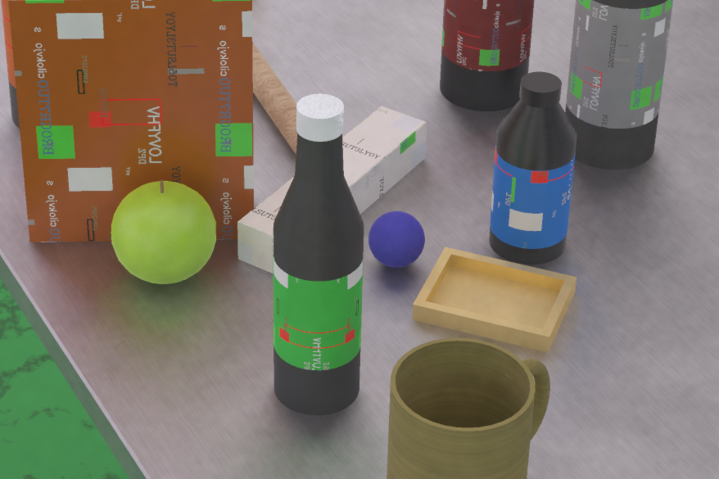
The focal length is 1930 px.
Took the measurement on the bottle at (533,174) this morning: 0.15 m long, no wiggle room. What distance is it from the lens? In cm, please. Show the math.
Actual span ≈ 15.0 cm (your figure)
Opposite edges: (526, 264), (541, 72)
Apparent span = √((541 - 526)² + (264 - 72)²) = 193 px
Distance = focal length × actual span / apparent span = 1930 × 15.0 / 193 = 150.0 cm
